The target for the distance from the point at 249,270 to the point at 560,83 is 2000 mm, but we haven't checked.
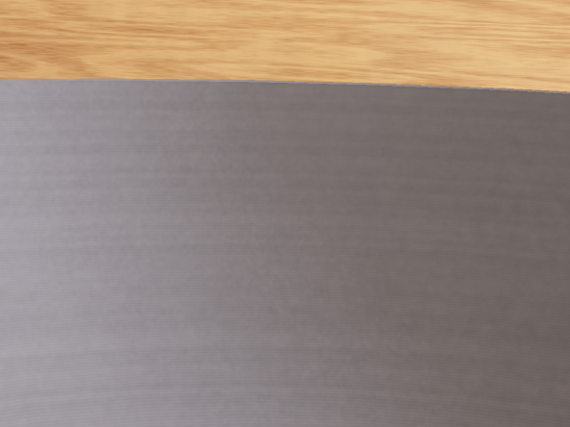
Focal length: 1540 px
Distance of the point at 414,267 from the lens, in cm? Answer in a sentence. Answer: The range from the camera to the point at 414,267 is 18.7 centimeters.
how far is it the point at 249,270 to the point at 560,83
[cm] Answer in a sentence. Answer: The point at 249,270 and the point at 560,83 are 233.4 centimeters apart.
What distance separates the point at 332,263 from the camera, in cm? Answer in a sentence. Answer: Along the camera's viewing axis, the point at 332,263 is 18.8 centimeters out.
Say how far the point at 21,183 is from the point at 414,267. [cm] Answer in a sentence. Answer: Going straight from the point at 21,183 to the point at 414,267 covers 4.8 centimeters.
